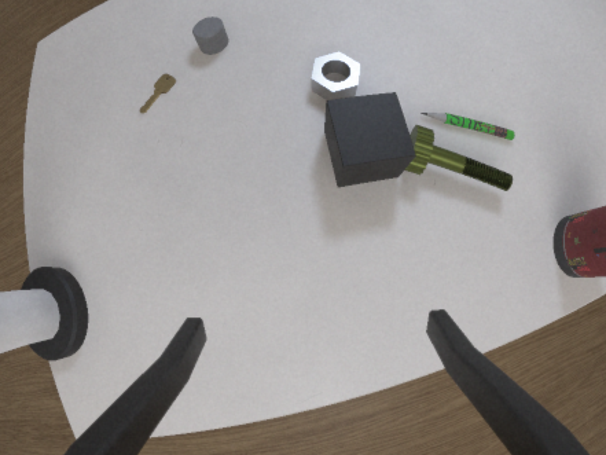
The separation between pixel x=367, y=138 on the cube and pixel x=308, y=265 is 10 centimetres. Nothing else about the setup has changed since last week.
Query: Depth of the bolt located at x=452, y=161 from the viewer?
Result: 22 centimetres
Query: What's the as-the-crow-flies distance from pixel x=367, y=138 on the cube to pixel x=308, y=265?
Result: 10 centimetres
